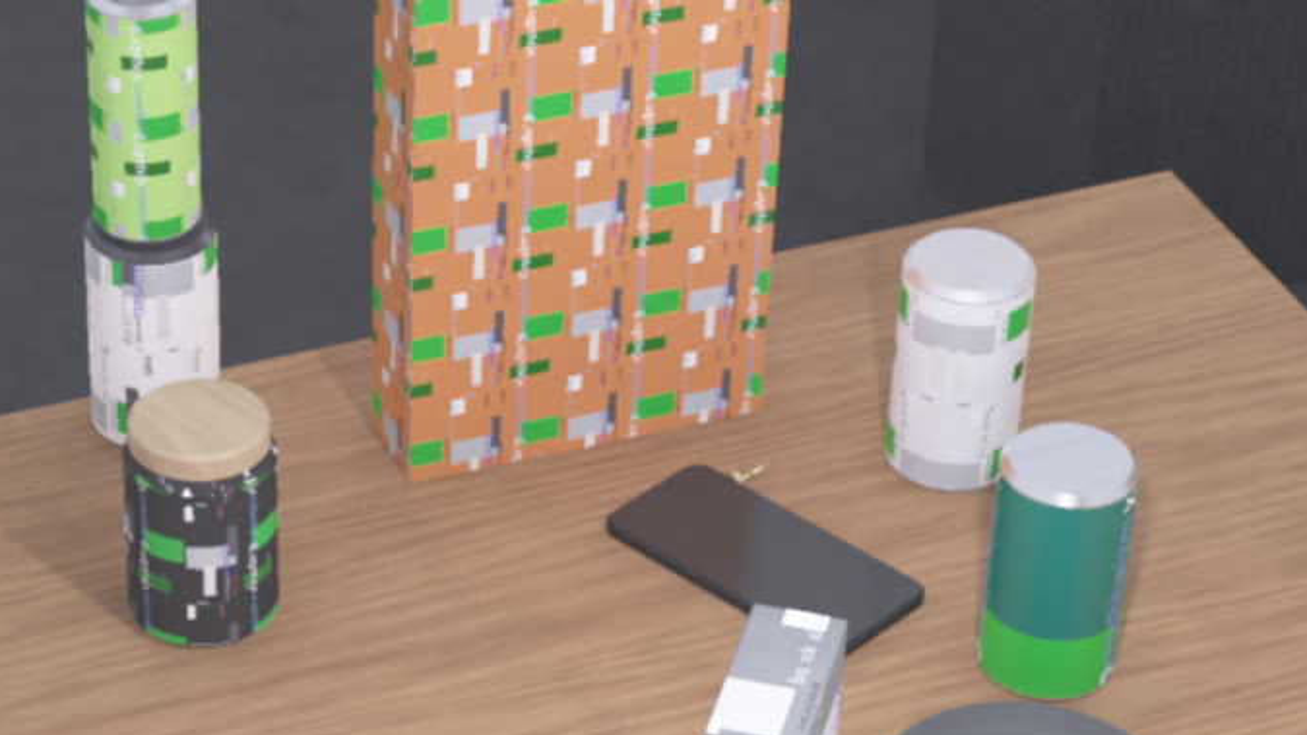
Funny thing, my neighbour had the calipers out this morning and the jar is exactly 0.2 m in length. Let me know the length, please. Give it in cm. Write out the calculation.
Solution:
Real size ≈ 20.0 cm (as stated)
There's nothing to calculate: the length is 20.0 cm.
